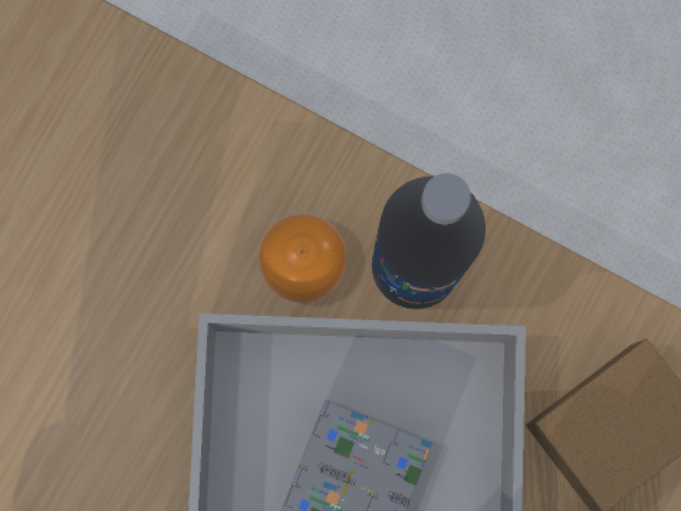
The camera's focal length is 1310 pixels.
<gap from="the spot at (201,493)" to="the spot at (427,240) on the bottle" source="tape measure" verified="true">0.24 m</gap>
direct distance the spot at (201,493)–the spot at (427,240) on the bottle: 0.24 m
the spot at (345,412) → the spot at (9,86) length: 0.326 m
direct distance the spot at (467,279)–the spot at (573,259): 0.074 m
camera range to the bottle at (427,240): 0.709 m
